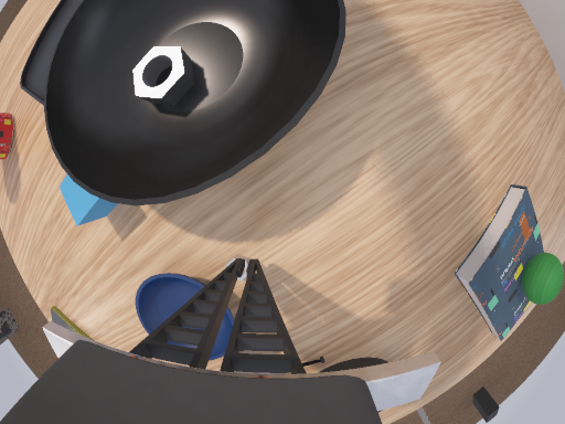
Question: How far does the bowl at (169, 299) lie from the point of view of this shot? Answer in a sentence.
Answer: I'd say 16.7 cm.

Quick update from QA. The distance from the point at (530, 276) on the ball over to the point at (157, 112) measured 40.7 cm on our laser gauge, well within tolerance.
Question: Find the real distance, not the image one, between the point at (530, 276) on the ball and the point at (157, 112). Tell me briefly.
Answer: Straight line: 40.7 cm.

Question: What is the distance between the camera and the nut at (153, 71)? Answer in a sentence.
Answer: It's 13.6 cm away.

